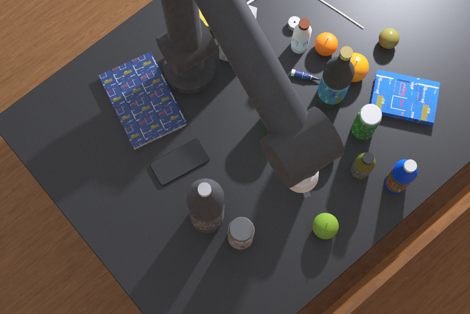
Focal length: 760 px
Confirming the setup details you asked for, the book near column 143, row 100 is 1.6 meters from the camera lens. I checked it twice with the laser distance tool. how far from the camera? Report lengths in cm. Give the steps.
Depth: about 160.0 cm (as stated)
No estimate is needed, so the answer is 160.0 cm.
